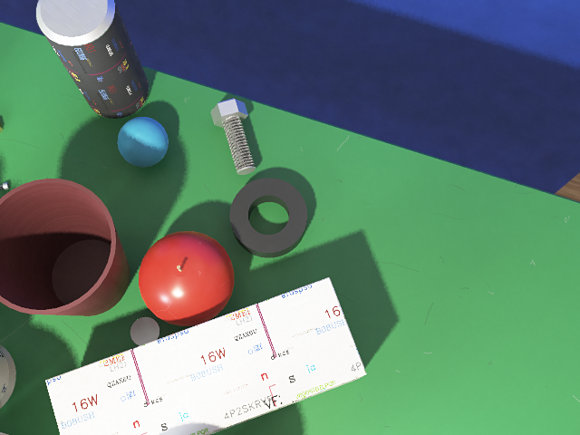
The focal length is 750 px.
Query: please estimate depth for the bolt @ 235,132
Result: Roughly 59.8 cm.
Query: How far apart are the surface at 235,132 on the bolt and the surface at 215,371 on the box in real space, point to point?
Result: It's about 19.7 cm.
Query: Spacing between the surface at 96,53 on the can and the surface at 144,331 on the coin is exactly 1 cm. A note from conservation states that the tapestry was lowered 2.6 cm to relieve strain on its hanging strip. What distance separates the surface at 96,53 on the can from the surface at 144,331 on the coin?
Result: 1 cm can't be right. It looks like about 21 cm.
